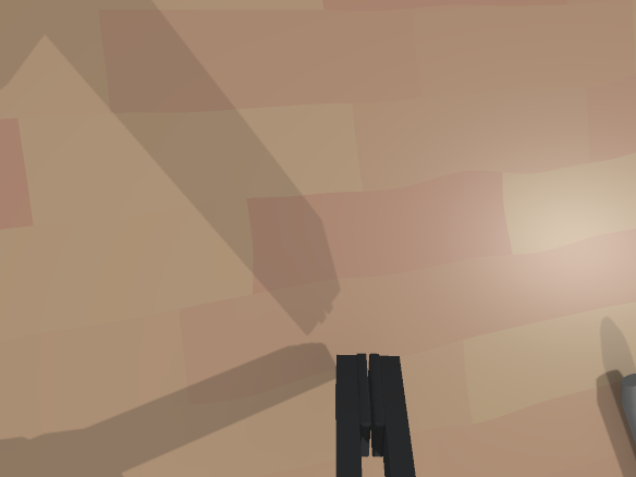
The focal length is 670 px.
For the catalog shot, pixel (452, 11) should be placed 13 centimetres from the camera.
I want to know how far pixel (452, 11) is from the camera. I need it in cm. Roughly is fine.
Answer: 17 centimetres
